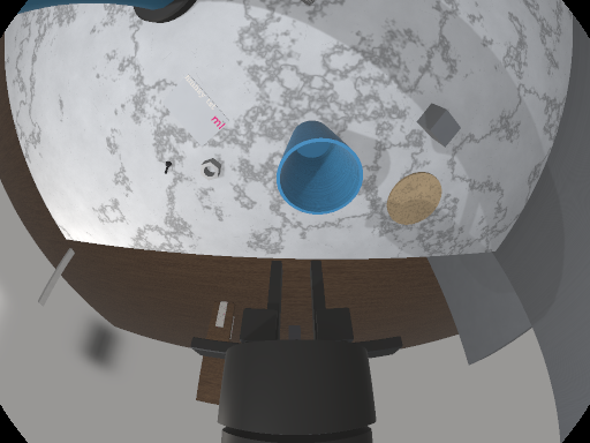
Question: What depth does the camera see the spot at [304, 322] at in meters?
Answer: 2.499 m

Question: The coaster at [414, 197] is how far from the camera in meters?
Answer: 0.311 m

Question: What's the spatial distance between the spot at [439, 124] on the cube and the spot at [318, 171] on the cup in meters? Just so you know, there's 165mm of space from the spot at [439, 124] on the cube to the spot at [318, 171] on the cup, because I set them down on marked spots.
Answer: 0.165 m

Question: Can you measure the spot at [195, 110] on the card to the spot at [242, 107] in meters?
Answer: 0.063 m

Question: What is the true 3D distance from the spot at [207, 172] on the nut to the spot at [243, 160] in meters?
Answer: 0.055 m

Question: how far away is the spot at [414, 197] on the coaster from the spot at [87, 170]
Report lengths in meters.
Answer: 0.591 m

